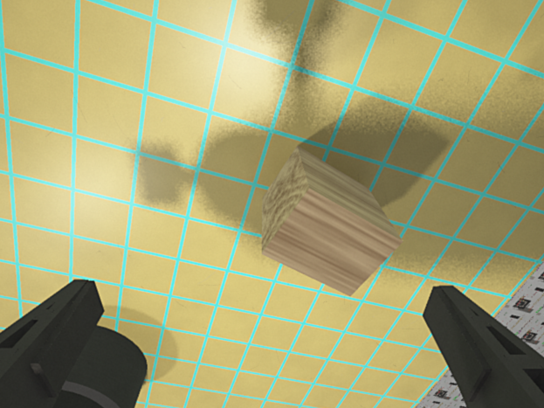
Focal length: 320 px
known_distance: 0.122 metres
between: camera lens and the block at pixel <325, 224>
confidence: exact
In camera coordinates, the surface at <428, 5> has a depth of 0.131 metres.
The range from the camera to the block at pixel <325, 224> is 0.122 metres.
